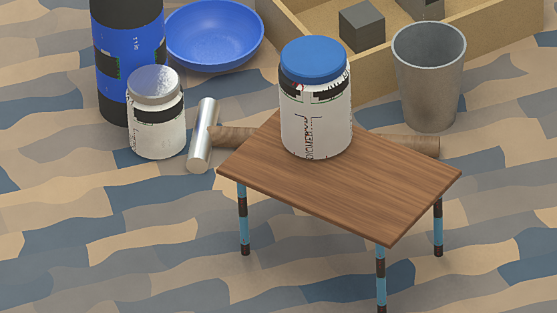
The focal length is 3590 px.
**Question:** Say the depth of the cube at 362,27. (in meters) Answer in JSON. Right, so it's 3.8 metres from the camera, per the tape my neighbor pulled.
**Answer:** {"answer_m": 3.8}

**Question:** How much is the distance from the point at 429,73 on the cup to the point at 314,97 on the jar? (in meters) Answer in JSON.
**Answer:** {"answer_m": 0.2}

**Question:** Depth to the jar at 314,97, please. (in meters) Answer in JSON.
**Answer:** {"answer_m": 3.5}

